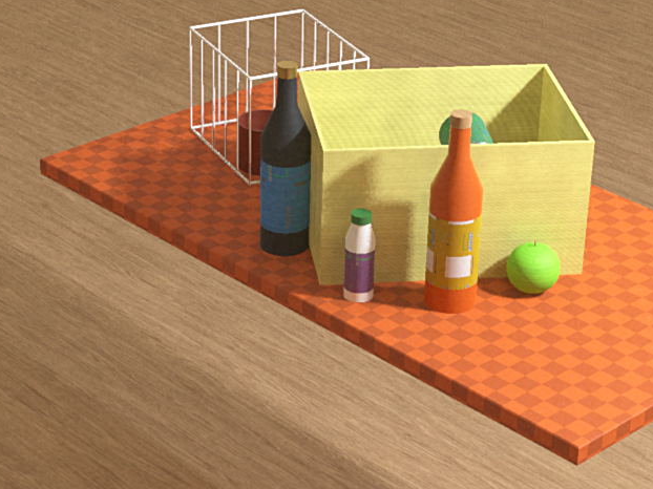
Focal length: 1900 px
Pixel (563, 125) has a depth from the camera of 2.94 m.
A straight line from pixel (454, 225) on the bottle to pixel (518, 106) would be 0.44 m long.
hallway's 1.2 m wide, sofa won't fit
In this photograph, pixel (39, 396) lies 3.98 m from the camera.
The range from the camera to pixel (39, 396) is 3.98 m.
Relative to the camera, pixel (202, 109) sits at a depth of 3.26 m.
